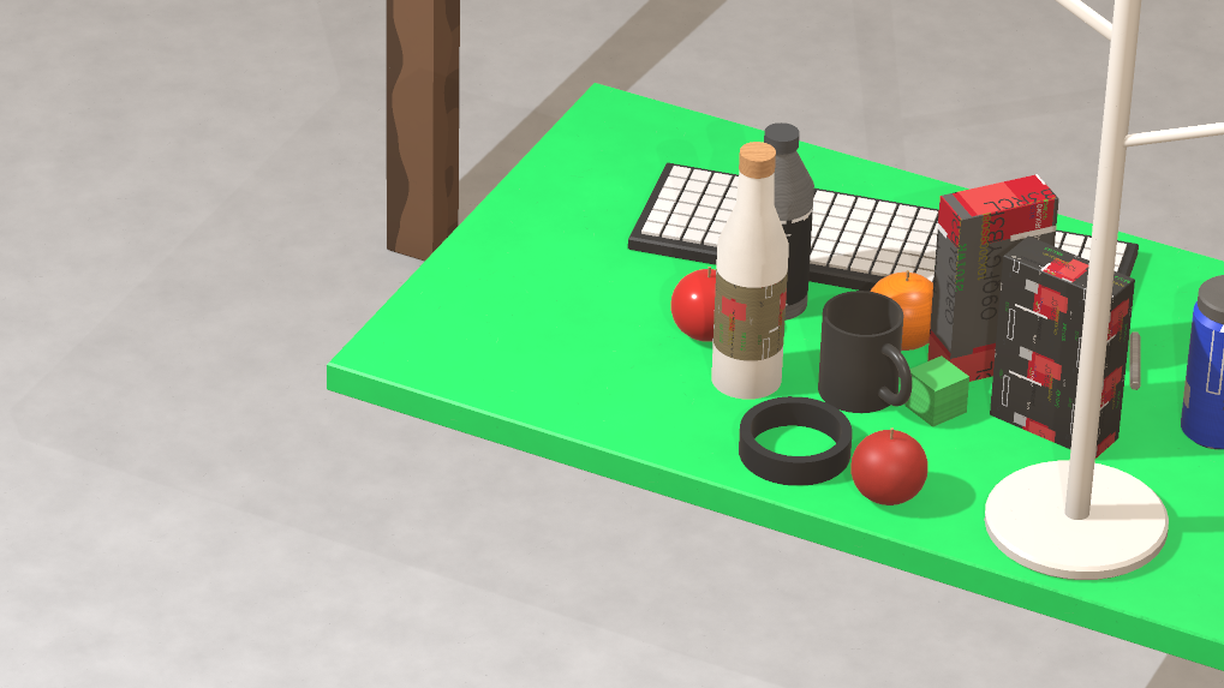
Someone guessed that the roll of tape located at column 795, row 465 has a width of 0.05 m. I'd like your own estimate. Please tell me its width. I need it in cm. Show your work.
Distance ≈ 414.0 cm
Opposite edges: (739, 441), (851, 441)
Span in the image = 851 - 739 = 112 px
Focal length ≈ 4980 px
Actual span = distance × span in the image / focal length = 414.0 × 112 / 4980 = 9.3 cm
